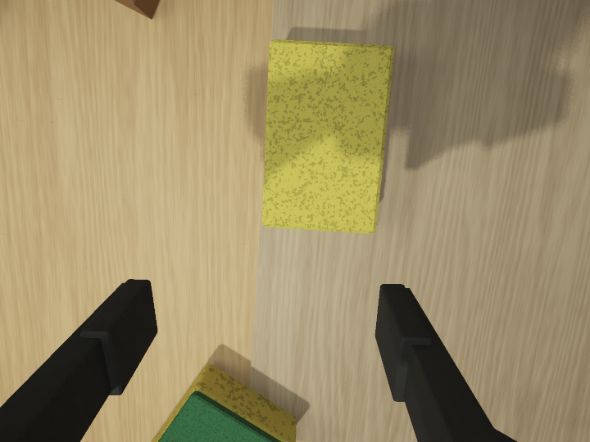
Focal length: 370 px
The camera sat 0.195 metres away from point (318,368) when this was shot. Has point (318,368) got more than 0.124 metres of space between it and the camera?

yes

